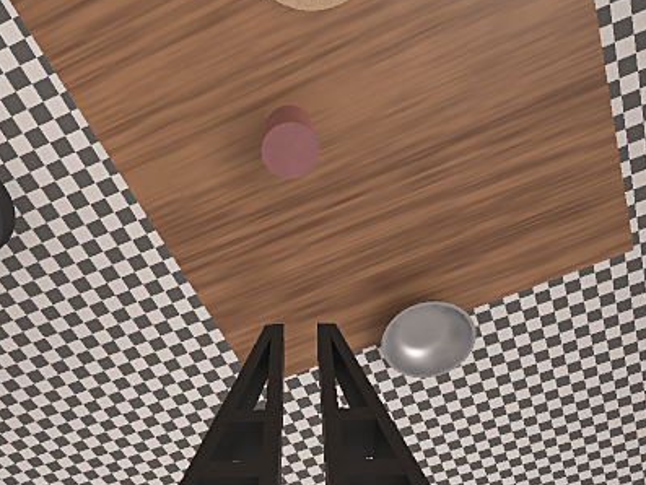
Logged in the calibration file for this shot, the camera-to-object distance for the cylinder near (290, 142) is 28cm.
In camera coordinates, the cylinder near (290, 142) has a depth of 28cm.
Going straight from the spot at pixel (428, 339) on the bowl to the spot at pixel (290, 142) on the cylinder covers 24cm.
